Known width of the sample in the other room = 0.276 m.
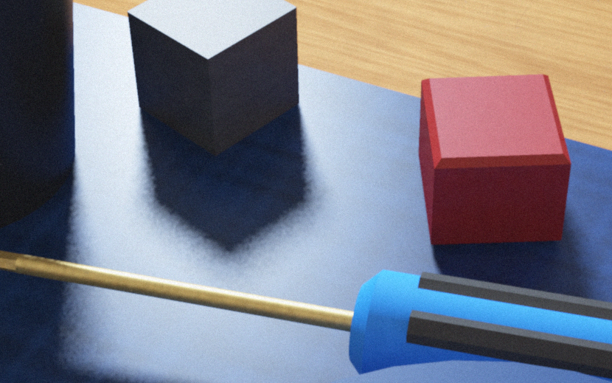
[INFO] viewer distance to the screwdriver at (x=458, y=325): 0.238 m.
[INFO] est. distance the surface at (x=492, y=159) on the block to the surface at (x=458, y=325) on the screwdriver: 0.042 m.
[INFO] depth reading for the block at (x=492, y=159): 0.268 m.
